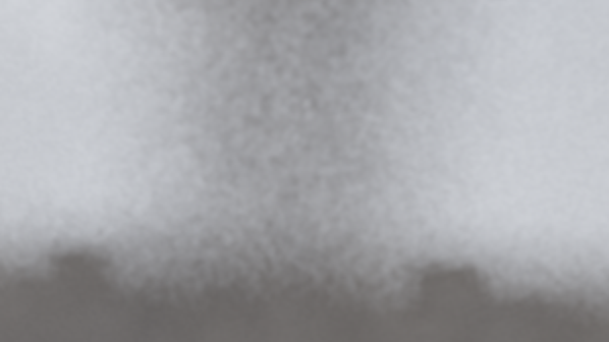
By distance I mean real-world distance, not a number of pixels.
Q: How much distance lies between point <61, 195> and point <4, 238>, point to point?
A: I get 1 cm.
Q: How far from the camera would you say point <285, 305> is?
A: Depth: 15 cm.
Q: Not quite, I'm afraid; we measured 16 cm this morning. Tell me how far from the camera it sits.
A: 16 cm from the camera.
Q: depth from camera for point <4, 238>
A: That's 16 cm.
